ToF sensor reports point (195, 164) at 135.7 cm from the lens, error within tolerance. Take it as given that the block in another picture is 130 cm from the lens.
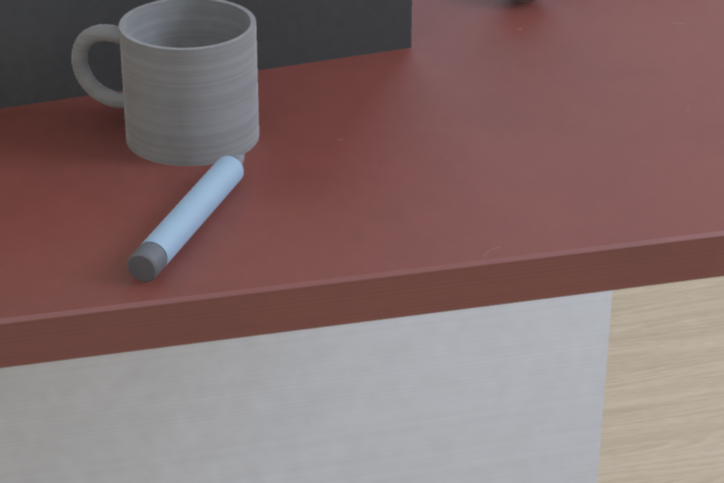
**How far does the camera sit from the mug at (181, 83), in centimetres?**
Roughly 132.5 cm

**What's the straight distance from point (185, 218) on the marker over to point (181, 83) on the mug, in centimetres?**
Roughly 12.5 cm

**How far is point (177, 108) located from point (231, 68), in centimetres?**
Roughly 4.8 cm

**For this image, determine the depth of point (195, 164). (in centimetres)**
135.7 cm

